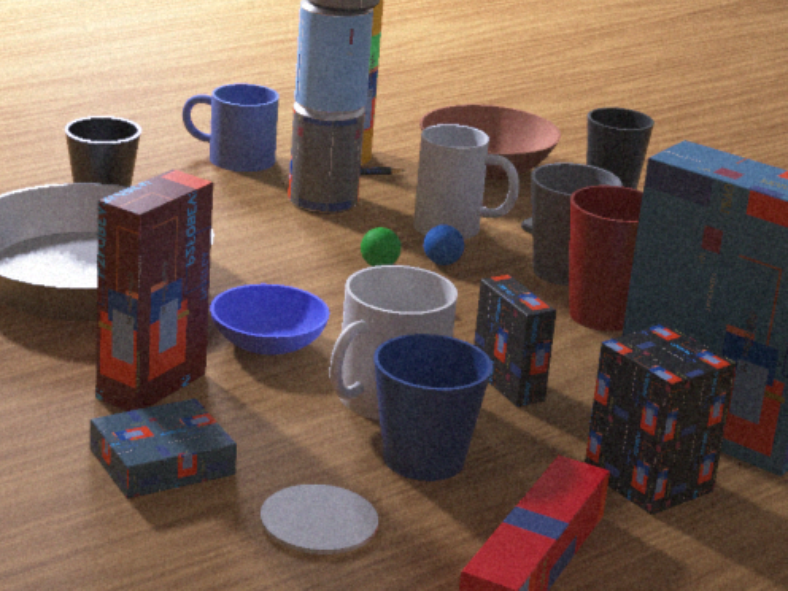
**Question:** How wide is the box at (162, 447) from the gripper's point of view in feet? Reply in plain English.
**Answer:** I'd say 0.3 ft.

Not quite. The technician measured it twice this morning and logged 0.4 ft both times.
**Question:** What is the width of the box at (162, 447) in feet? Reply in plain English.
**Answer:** That's given as 0.4 ft.

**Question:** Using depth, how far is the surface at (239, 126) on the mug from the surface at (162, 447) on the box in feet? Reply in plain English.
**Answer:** It comes to 2.6 ft.

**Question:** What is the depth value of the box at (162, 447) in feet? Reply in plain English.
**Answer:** Depth: 5.3 ft.

